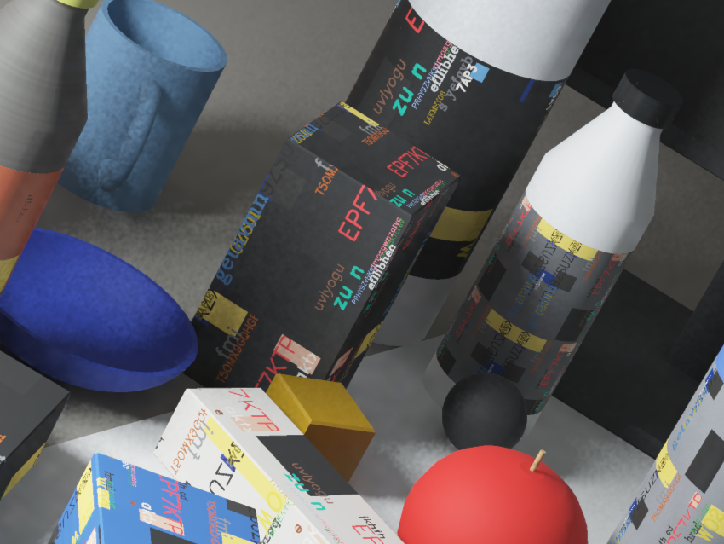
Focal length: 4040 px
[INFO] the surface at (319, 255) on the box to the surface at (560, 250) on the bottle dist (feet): 0.5
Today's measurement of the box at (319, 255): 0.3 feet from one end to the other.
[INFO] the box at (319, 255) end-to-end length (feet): 0.3
